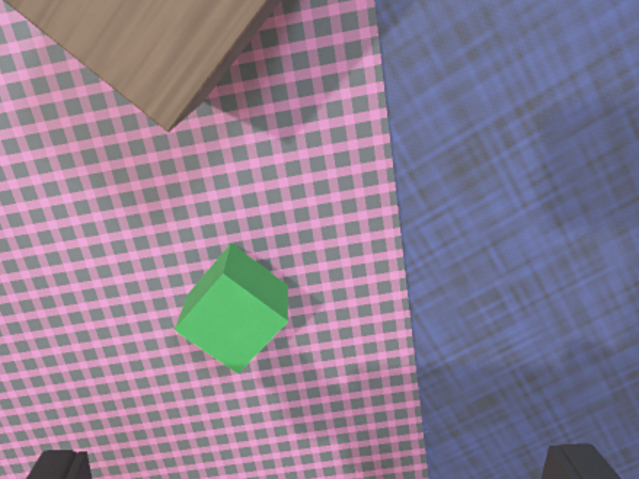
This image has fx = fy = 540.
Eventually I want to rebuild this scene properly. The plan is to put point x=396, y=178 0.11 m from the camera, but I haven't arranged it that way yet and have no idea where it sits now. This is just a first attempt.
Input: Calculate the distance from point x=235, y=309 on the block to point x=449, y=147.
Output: Roughly 0.094 m
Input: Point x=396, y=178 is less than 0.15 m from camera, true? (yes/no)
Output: No
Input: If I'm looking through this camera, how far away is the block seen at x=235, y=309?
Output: Roughly 0.181 m
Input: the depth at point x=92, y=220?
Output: Roughly 0.196 m
